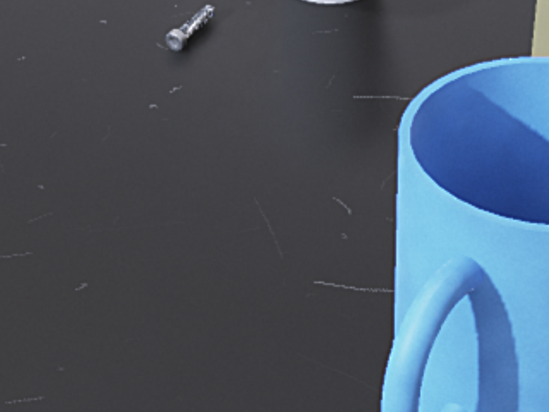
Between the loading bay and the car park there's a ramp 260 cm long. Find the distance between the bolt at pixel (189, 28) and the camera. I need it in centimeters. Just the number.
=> 60.4
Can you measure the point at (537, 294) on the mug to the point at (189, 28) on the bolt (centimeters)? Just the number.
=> 30.6
